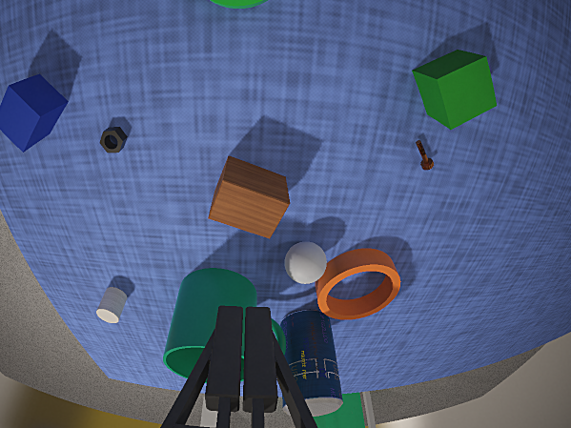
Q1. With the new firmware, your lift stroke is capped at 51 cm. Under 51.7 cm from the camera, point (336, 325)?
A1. yes

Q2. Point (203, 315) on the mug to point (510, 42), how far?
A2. 37.8 cm

